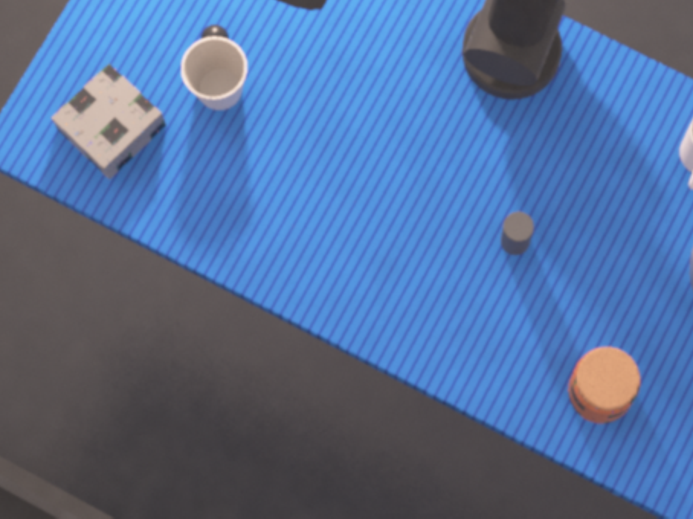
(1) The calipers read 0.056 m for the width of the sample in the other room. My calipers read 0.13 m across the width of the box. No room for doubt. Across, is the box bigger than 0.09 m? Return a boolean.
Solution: true
